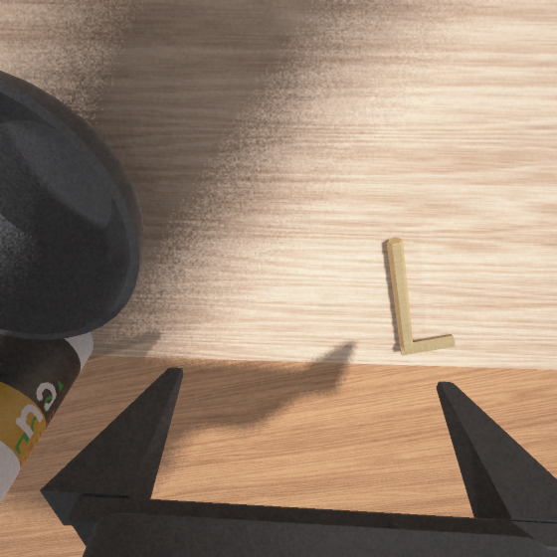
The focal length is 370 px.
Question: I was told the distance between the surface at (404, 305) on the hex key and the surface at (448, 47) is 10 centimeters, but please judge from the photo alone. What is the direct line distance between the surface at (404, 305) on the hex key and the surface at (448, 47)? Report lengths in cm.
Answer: approx 10.2 centimeters

